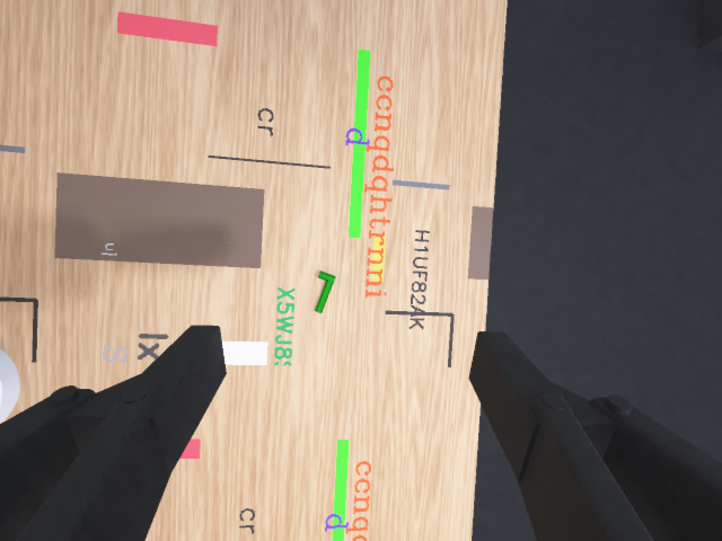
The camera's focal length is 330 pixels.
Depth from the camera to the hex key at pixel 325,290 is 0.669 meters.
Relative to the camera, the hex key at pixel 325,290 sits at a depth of 0.669 meters.
